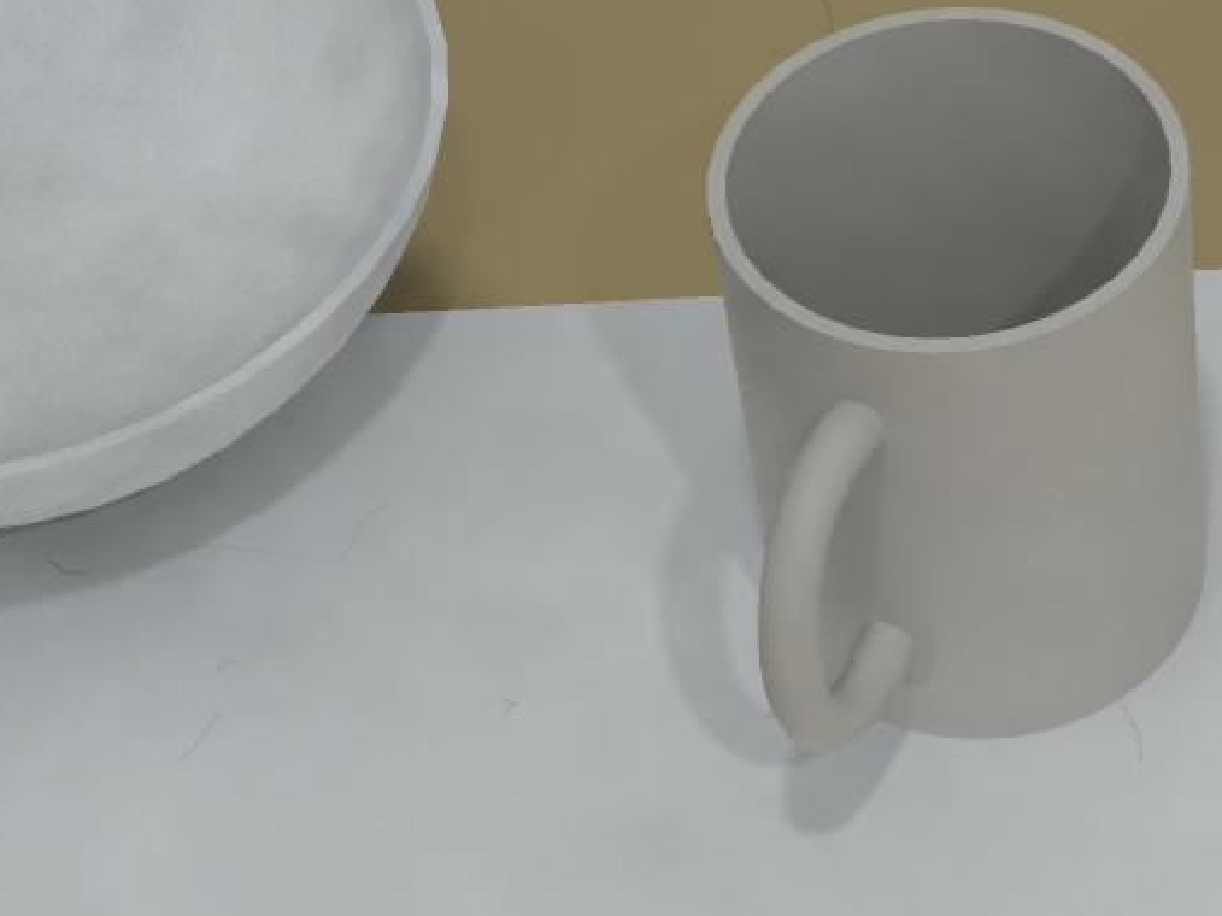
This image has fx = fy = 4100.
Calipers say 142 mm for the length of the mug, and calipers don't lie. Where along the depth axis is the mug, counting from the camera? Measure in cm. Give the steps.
Actual size = 14.2 cm (given)
Edge pixels: (934, 11), (992, 736)
Size in pixels = √((992 - 934)² + (736 - 11)²) = 727 px
Distance = focal length · actual size / size in pixels = 4100 · 14.2 / 727 = 80.1 cm
